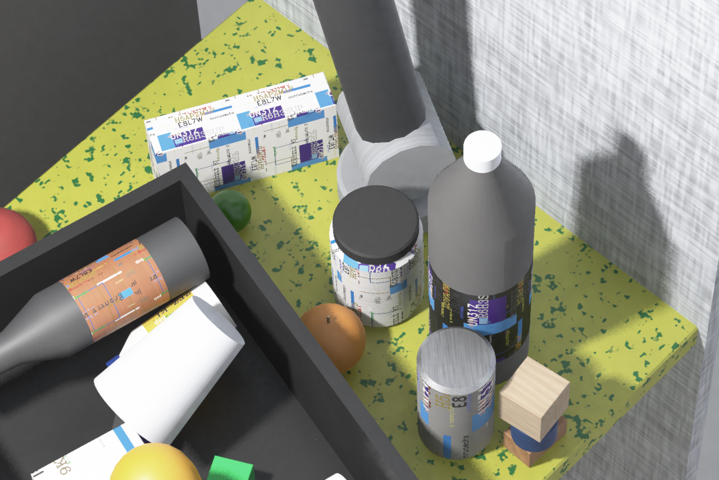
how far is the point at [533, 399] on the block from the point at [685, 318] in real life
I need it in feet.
0.7

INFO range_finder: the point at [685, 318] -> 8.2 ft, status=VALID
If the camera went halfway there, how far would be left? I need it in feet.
4.1

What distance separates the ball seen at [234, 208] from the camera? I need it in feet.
8.3

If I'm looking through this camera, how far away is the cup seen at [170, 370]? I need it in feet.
7.6

